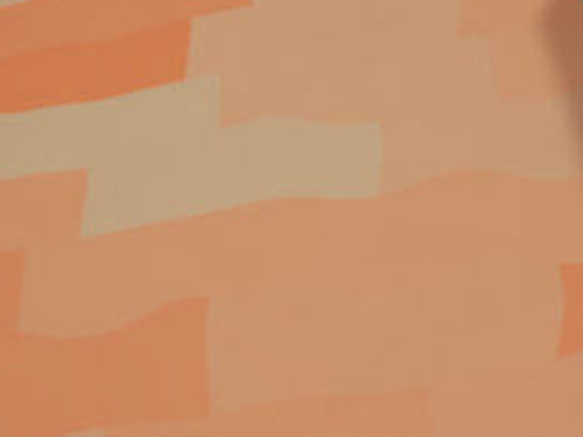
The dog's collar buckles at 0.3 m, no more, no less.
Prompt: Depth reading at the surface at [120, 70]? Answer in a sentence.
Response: In camera coordinates, the surface at [120, 70] has a depth of 0.192 m.

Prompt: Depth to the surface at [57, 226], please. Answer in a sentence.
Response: In camera coordinates, the surface at [57, 226] has a depth of 0.173 m.

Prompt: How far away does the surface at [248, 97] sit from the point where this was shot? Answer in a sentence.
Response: Along the camera's viewing axis, the surface at [248, 97] is 0.18 m out.

